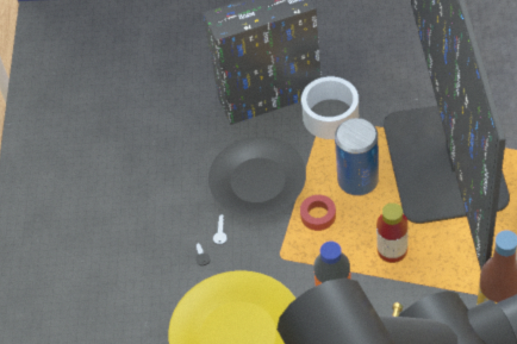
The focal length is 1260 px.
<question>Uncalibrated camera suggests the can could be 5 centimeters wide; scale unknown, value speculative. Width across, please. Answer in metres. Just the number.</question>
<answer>0.06</answer>
